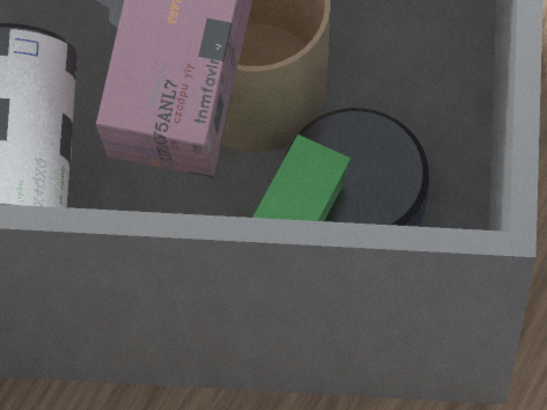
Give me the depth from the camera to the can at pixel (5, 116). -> roughly 179 centimetres
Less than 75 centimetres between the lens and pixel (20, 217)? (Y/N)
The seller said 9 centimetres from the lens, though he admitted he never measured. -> N
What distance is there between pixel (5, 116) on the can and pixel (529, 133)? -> roughly 29 centimetres
